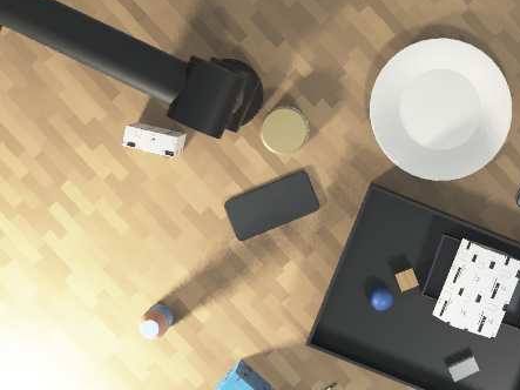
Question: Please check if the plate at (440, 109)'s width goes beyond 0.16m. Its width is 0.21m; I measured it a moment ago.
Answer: Yep.

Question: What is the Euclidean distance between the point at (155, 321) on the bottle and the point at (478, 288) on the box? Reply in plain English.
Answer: Straight line: 0.47m.

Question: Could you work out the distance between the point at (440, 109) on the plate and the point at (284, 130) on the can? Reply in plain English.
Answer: Straight line: 0.24m.

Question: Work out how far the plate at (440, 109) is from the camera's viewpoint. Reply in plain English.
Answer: The camera is 3.07m from the plate at (440, 109).

